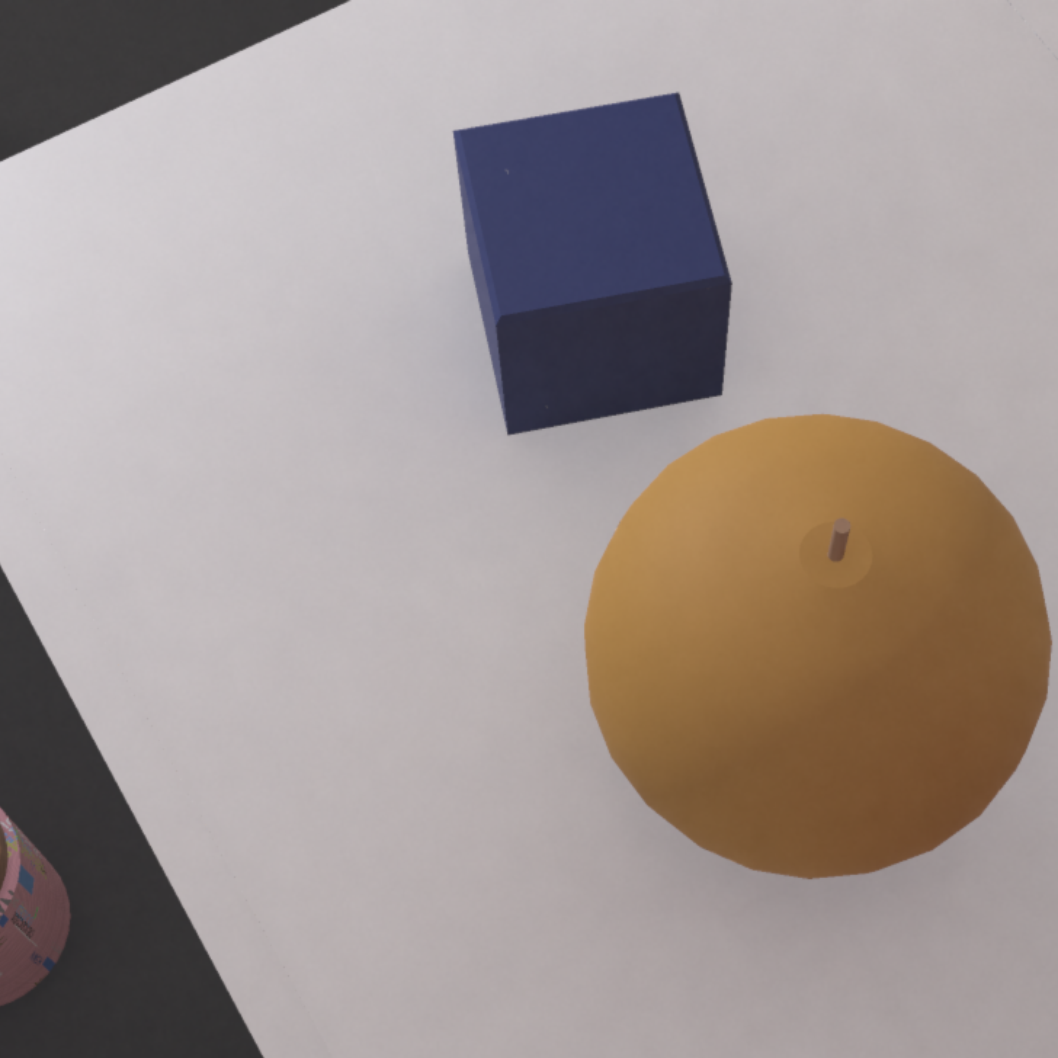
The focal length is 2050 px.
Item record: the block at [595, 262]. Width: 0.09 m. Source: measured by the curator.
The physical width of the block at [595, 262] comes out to 0.09 m.
